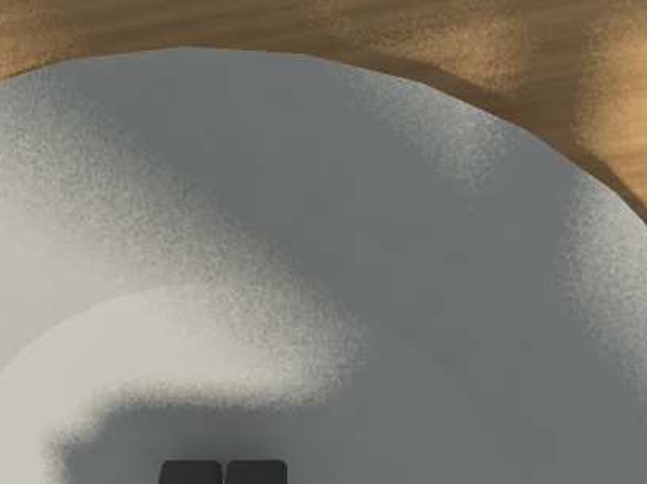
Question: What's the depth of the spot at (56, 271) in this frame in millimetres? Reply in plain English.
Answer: Measured from the camera, the spot at (56, 271) is 129 millimeters away.

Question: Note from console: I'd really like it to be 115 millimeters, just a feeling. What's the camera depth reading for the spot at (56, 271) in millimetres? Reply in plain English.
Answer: In camera coordinates, the spot at (56, 271) has a depth of 129 millimeters.

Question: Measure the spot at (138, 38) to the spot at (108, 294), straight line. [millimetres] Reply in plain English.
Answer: The Euclidean distance from the spot at (138, 38) to the spot at (108, 294) measures 40 millimeters.

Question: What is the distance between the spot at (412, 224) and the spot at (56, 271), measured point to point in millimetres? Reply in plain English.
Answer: The direct distance between the spot at (412, 224) and the spot at (56, 271) works out to 55 millimeters.

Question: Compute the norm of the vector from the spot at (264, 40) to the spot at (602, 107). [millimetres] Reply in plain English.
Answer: As the crow flies, the spot at (264, 40) to the spot at (602, 107) is 51 millimeters.

